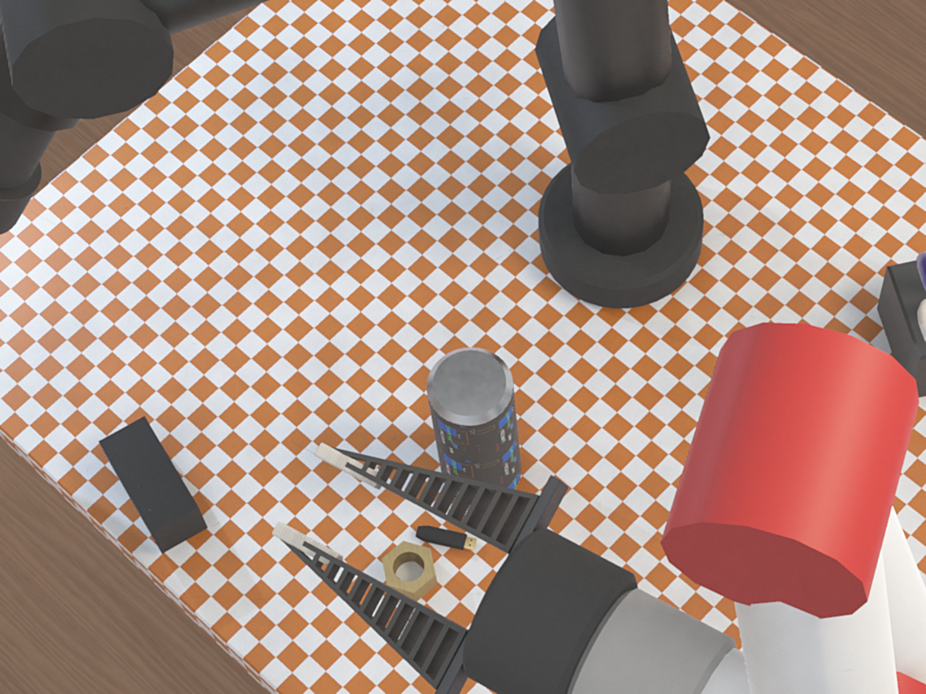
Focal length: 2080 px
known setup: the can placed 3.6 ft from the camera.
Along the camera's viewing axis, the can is 3.6 ft out.
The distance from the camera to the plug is 3.9 ft.
